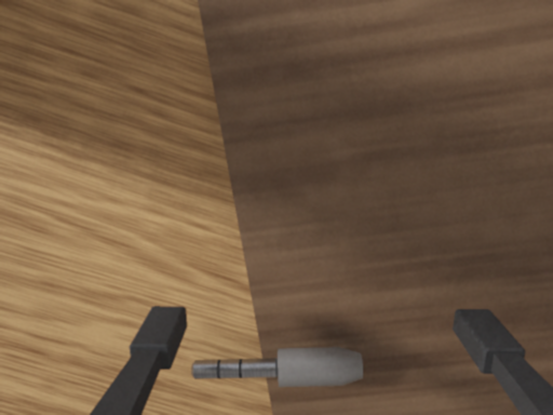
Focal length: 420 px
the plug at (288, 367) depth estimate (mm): 141
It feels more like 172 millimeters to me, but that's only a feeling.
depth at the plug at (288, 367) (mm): 141
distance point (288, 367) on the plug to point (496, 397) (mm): 80
